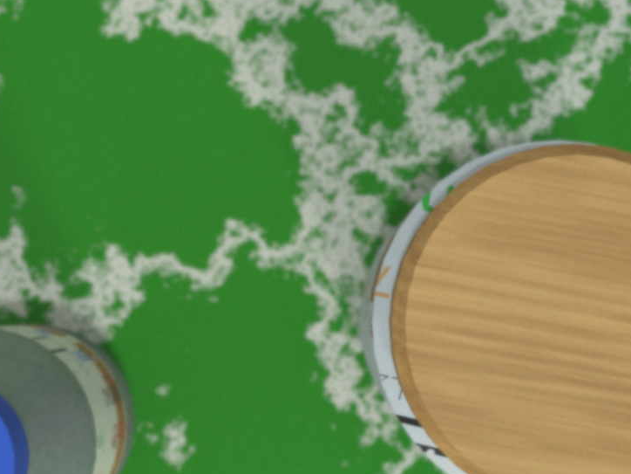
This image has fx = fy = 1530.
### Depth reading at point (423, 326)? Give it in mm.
238mm.

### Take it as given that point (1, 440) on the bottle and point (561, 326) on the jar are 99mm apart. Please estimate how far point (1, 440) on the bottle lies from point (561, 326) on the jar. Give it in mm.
99mm.

